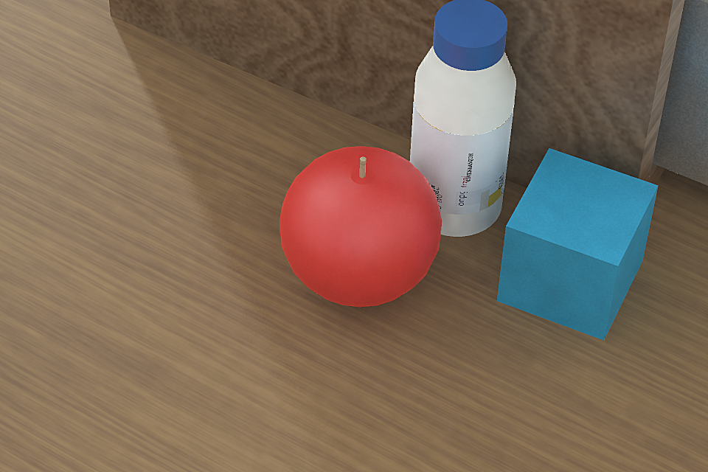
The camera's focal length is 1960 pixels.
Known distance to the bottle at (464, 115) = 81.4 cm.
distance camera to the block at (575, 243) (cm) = 80.6
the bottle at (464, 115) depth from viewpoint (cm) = 81.4
